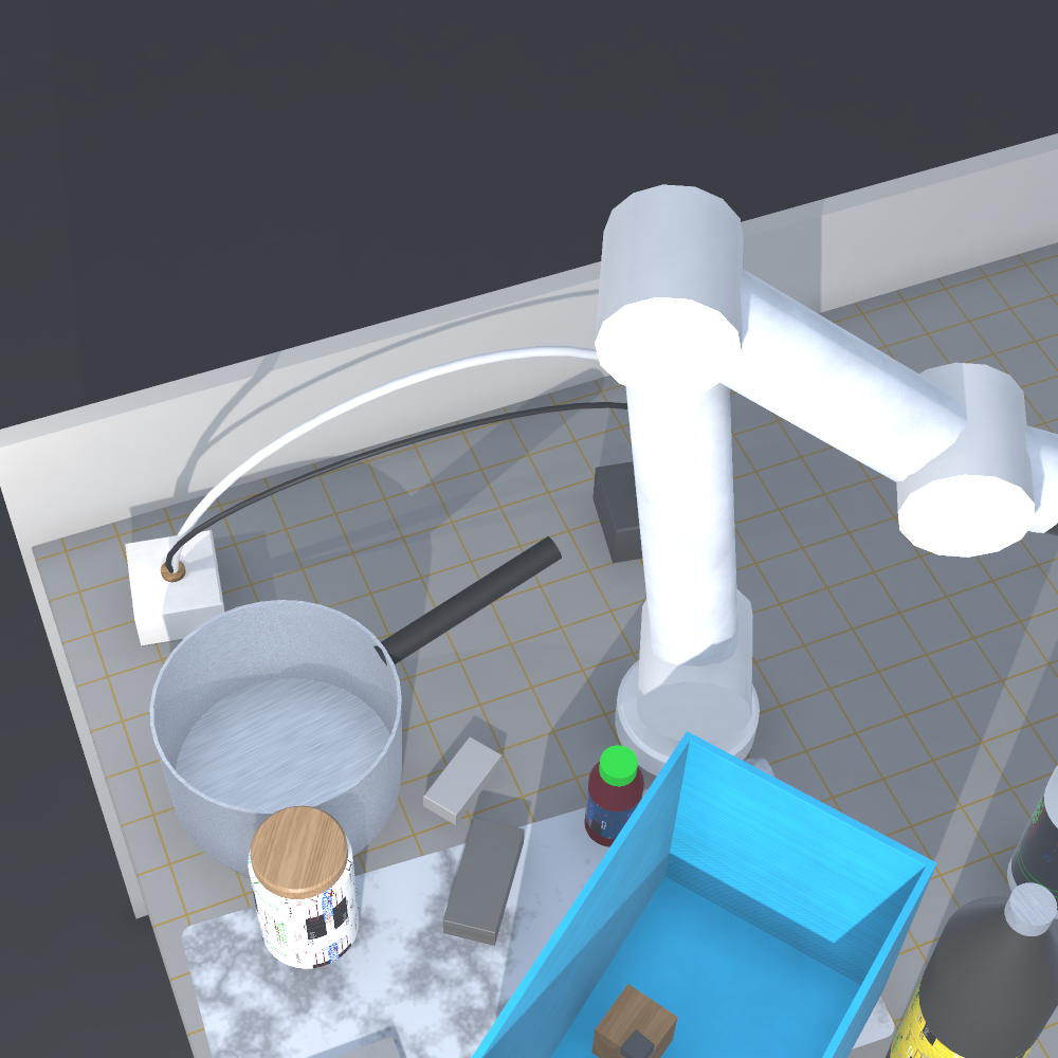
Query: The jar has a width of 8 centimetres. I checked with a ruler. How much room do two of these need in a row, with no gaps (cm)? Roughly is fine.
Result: 16 centimetres
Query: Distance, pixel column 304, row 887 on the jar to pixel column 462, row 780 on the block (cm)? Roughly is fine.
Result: 24 centimetres
